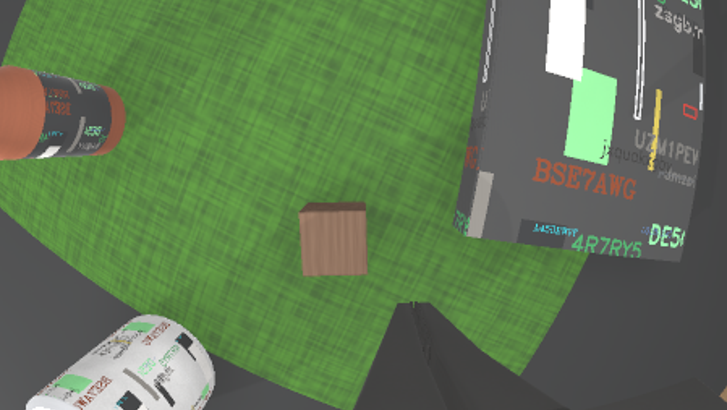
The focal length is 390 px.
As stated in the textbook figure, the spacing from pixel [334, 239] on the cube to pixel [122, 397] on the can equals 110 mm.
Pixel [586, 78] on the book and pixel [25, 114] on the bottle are 233 mm apart.
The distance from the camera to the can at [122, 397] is 118 mm.
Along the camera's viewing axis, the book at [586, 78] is 148 mm out.
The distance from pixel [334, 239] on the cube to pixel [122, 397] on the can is 110 mm.
